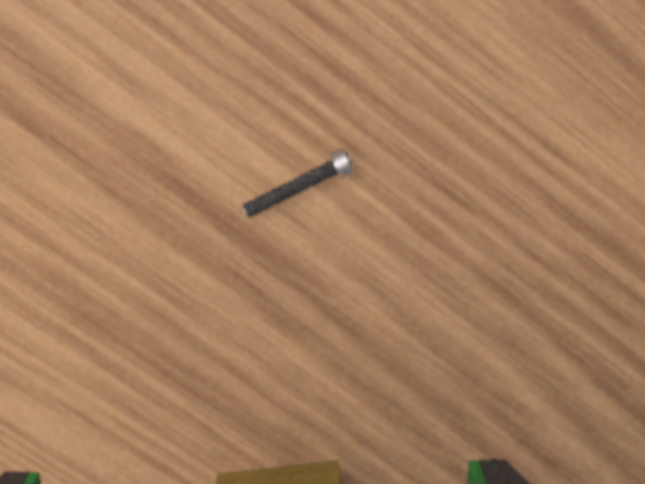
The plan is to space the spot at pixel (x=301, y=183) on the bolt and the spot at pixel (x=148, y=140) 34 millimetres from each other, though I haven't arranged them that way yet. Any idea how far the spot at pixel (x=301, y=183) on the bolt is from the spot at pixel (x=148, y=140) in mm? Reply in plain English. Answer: approx 54 millimetres
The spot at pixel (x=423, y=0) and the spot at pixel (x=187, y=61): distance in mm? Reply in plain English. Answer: About 78 millimetres apart.
